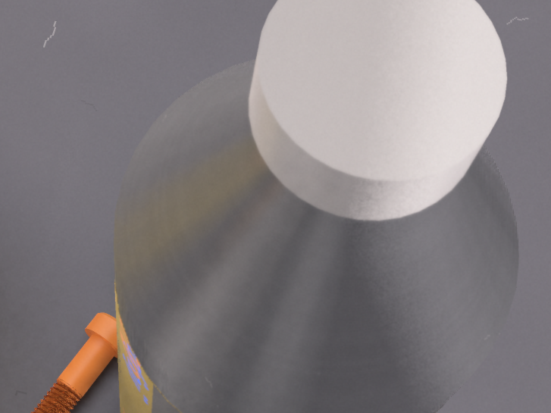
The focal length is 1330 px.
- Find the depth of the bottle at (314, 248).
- 6.9 inches
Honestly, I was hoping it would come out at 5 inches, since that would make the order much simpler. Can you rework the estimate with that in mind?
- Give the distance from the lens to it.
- 6.9 inches
